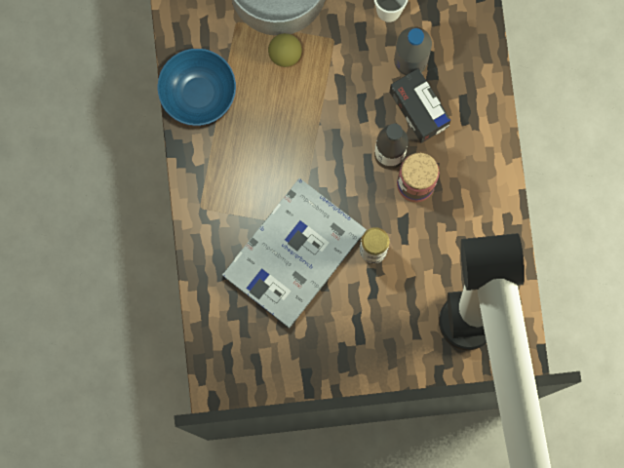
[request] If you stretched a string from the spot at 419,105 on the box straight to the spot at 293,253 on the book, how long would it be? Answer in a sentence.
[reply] It comes to 1.2 feet.
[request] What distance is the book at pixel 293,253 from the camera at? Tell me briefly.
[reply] Approximately 11.3 feet.
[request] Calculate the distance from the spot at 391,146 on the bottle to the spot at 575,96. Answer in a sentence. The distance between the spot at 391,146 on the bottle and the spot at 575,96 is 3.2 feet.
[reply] I get 3.2 feet.
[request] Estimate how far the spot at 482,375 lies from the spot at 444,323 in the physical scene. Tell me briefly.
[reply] 0.4 feet
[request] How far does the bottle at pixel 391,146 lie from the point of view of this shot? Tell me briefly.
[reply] Depth: 11.1 feet.
